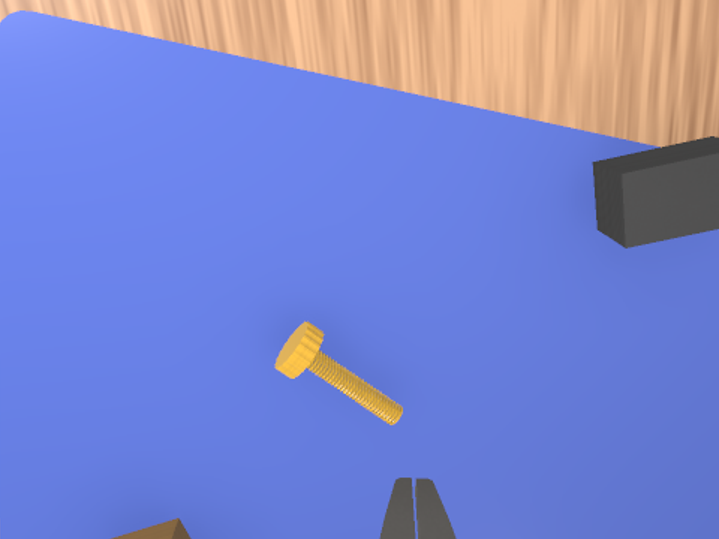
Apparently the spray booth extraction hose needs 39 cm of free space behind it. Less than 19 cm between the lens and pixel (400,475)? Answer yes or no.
no
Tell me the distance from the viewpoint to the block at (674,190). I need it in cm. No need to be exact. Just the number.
18
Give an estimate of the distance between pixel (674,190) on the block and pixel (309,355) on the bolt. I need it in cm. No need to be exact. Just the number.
12
